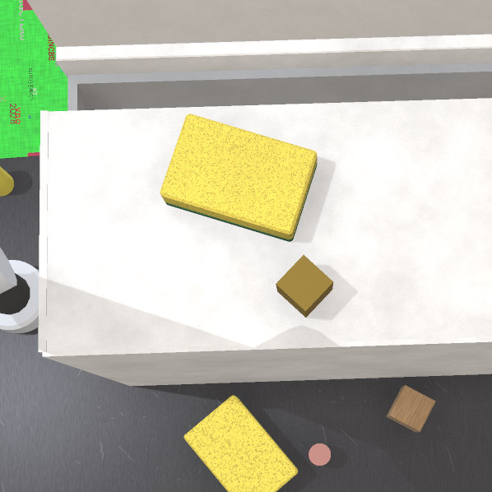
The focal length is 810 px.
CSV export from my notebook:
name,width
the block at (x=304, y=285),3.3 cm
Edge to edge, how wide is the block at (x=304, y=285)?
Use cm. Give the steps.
True size = 3.3 cm (from the question)
So the width is 3.3 cm.
